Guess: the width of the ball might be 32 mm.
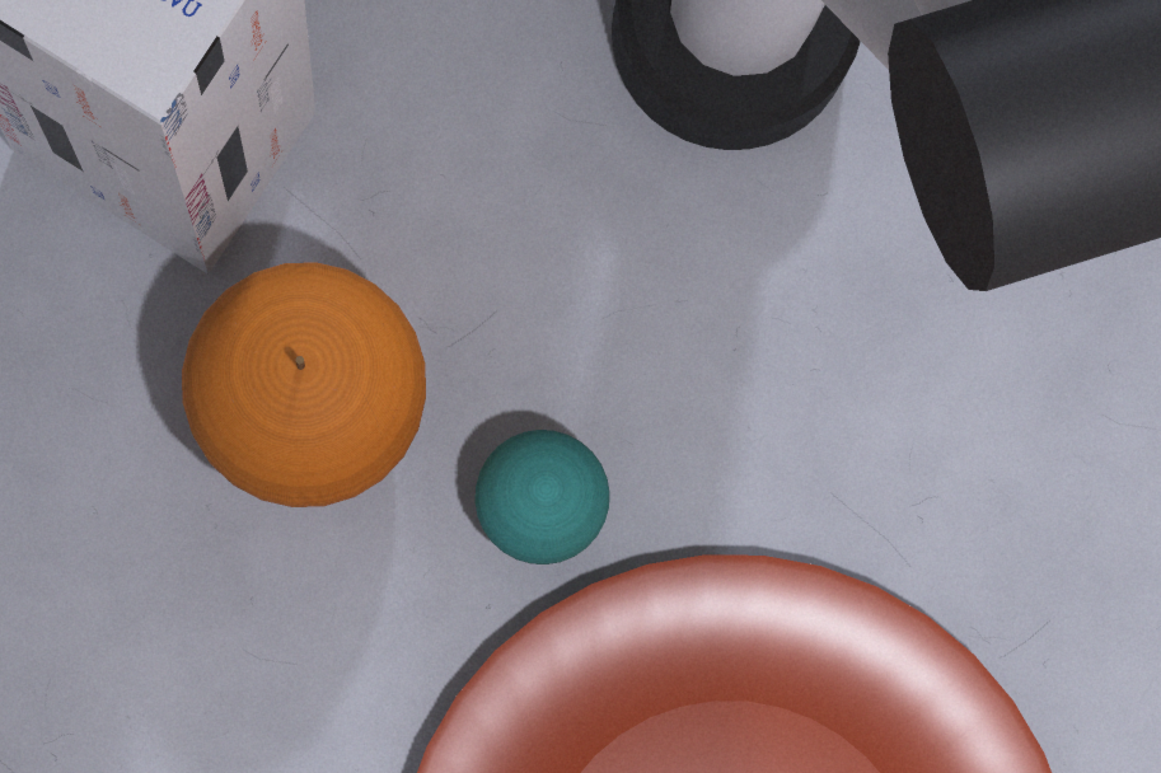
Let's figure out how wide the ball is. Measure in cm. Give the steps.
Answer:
Distance from the camera ≈ 88.1 cm
Endpoints: (482, 467), (602, 526)
Span in the image = sqrt((602 - 482)^2 + (526 - 467)^2) = 134 px
Focal length ≈ 2810 px
Actual span = distance from the camera * span in the image / focal length = 88.1 * 134 / 2810 = 4.2 cm
